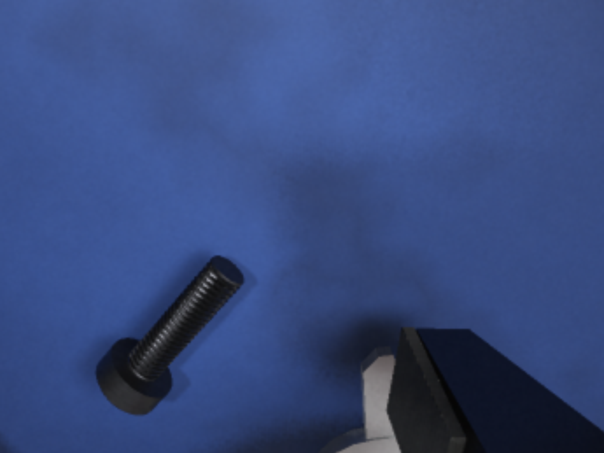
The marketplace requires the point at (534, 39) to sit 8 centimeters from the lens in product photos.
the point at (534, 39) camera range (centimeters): 9
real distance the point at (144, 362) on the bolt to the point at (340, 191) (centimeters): 4
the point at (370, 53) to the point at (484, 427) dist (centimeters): 5
